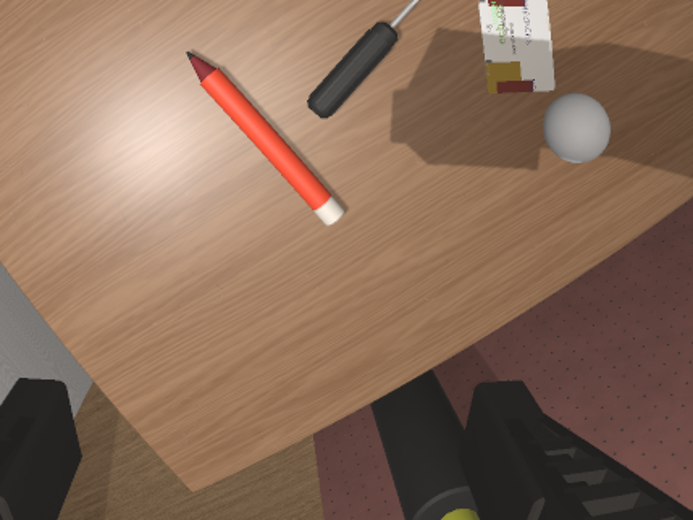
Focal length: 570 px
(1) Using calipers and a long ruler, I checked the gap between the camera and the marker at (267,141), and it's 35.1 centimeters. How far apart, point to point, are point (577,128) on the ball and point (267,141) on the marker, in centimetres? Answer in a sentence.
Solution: The vector from point (577,128) on the ball to point (267,141) on the marker has a length of 20.2 centimeters.
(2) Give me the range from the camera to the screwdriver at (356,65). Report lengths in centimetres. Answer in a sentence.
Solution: The camera is separated from the screwdriver at (356,65) by 34.2 centimeters.
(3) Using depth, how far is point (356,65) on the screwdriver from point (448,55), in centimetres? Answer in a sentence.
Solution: The distance from point (356,65) on the screwdriver to point (448,55) is 7 centimeters.
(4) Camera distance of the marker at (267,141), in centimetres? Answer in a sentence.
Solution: The camera sees the marker at (267,141) at a depth of 35.1 centimeters.
